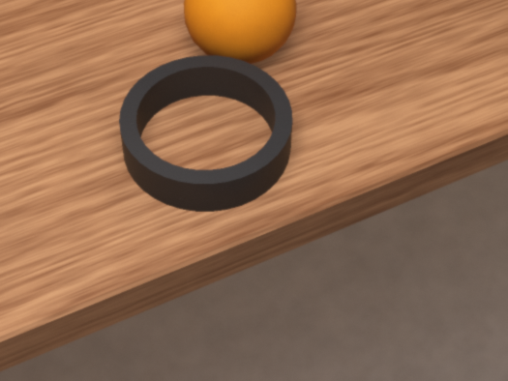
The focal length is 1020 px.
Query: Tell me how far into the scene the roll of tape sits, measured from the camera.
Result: 59.1 cm
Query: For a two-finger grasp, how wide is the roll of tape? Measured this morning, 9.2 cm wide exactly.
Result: 9.2 cm
